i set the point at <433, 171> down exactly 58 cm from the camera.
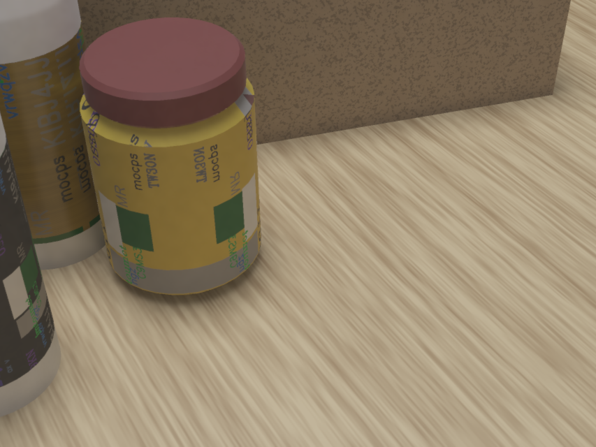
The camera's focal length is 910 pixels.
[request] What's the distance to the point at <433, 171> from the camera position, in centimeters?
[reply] 58
